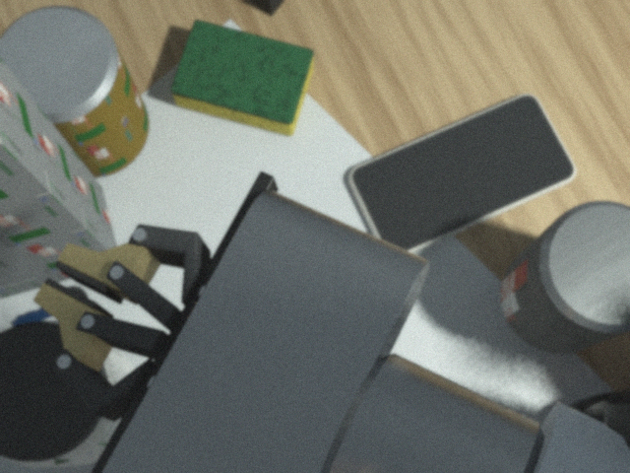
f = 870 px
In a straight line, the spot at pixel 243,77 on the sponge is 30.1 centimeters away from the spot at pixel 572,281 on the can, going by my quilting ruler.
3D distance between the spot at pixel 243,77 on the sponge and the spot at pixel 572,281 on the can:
30.1 centimeters
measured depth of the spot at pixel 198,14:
74.1 centimeters
